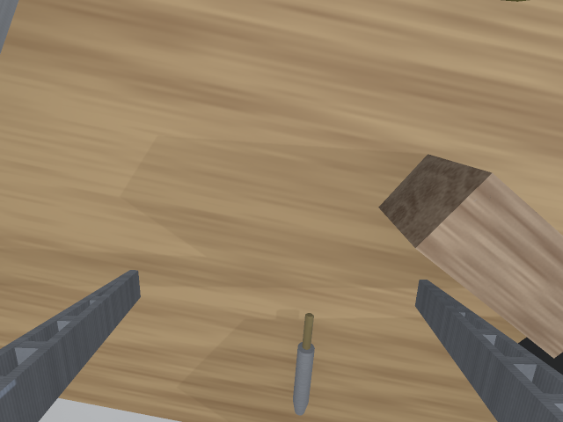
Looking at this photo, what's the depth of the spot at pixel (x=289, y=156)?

11.9 cm

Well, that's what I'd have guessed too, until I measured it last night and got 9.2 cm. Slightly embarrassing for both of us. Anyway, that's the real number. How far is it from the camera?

9.2 cm

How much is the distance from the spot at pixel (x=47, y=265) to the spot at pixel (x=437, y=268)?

13.5 cm

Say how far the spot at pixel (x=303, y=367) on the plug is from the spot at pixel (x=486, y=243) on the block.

7.4 cm

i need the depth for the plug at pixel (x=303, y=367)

10.8 cm

